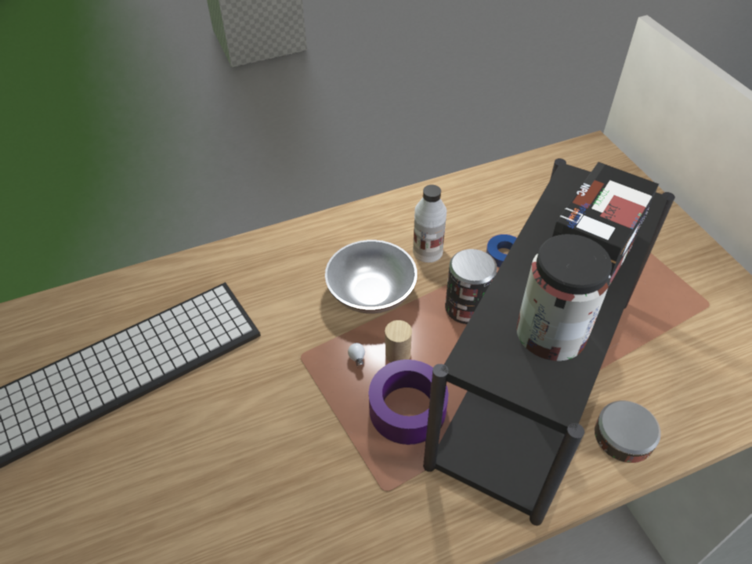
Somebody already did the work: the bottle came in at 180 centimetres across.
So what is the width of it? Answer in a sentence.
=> Roughly 5.2 centimetres. The 180 centimetres figure must have the wrong number or unit.
